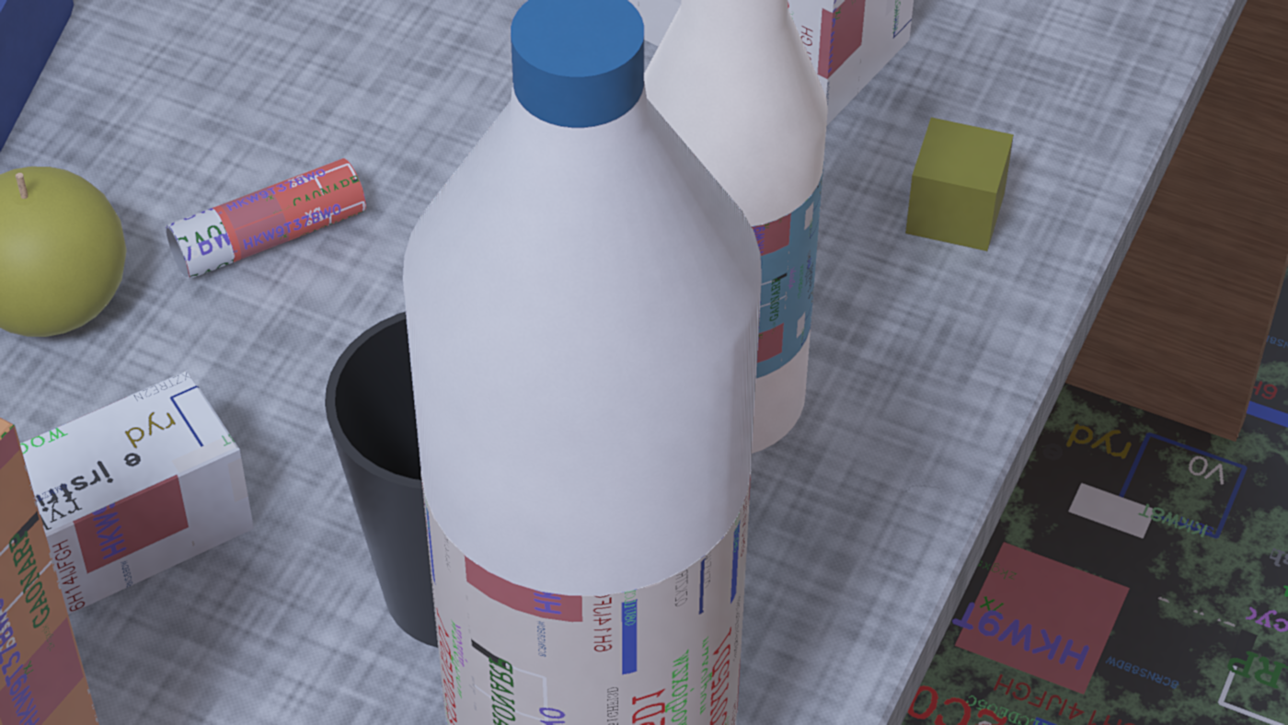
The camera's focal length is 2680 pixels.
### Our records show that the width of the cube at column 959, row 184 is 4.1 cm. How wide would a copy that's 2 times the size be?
8.2 cm

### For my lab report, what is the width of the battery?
Approx. 2.6 cm

